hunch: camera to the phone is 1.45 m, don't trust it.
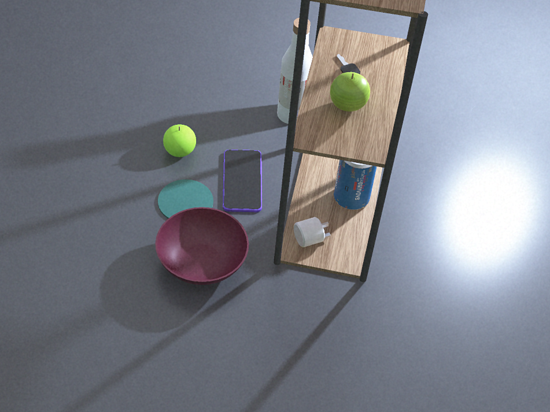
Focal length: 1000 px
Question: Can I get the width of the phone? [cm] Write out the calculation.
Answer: Depth ≈ 185.0 cm
Opposite edges: (223, 180), (261, 180)
Size in the image = 261 - 223 = 38 px
Actual size = depth · size in the image / focal length = 185.0 · 38 / 1000 = 7.0 cm
